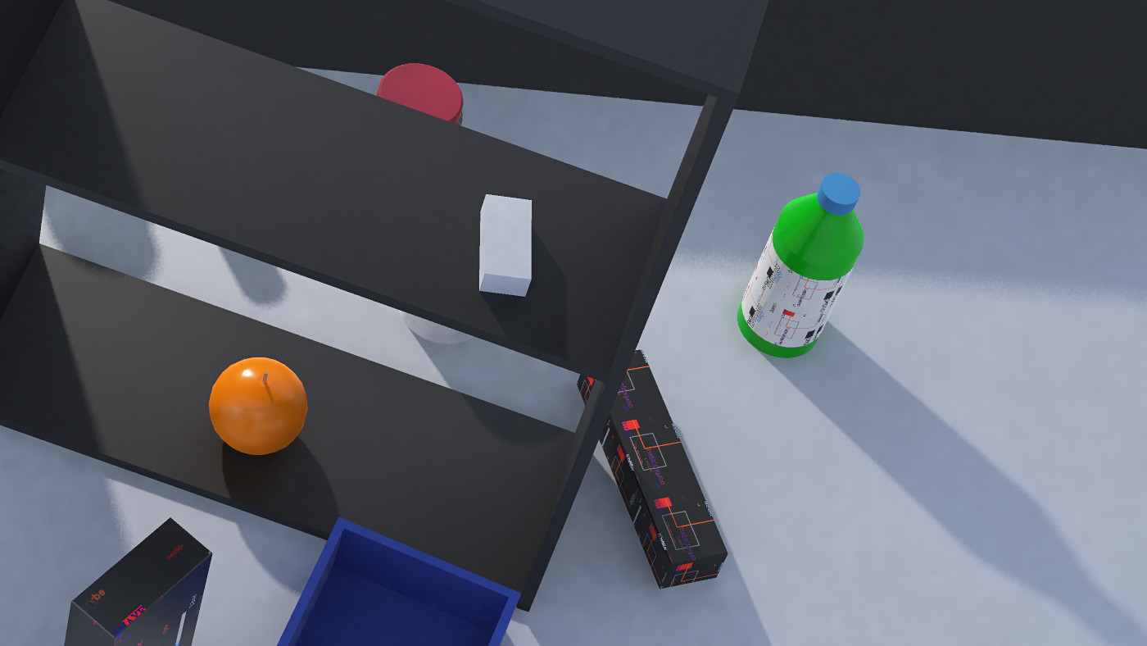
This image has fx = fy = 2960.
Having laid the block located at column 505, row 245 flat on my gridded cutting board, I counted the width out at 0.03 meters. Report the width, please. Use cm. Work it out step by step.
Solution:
Real size: about 3.0 cm, as given
So the width is 3.0 cm.
